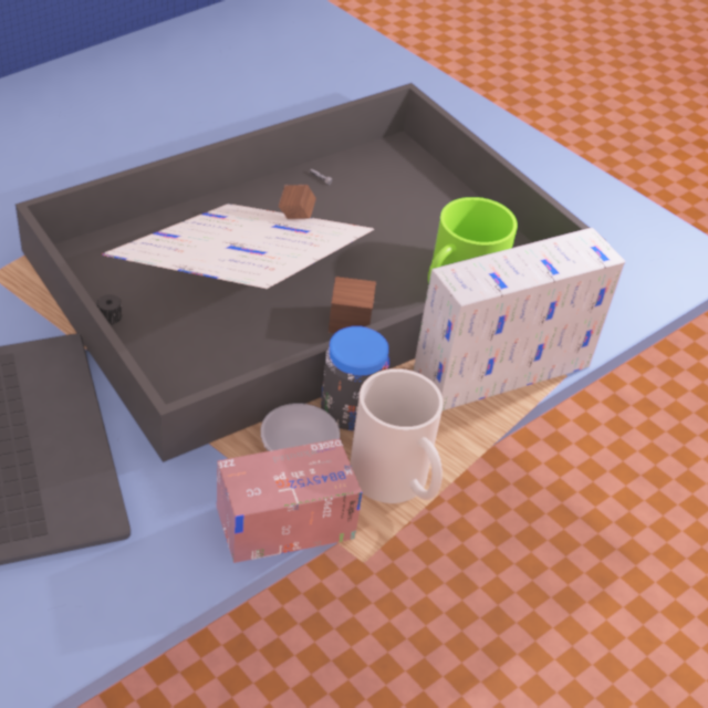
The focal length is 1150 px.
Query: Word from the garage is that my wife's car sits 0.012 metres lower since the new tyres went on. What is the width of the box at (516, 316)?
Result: around 0.22 metres
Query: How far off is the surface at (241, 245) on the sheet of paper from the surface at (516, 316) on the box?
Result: around 0.33 metres
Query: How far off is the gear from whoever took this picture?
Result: around 1.36 metres
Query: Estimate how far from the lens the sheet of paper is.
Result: around 1.36 metres
